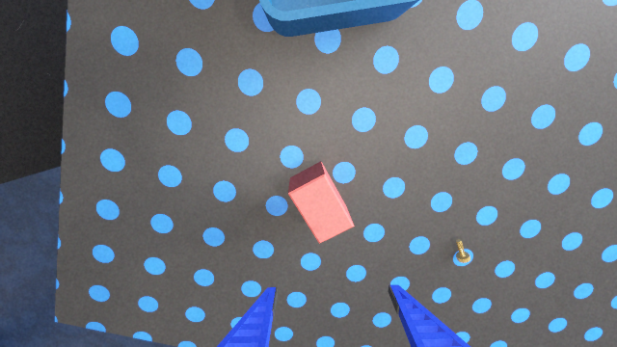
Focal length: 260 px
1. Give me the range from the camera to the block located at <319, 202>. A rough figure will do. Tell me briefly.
Depth: 19 centimeters.
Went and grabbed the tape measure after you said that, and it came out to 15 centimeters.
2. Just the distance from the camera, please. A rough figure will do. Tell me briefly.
Depth: 15 centimeters.
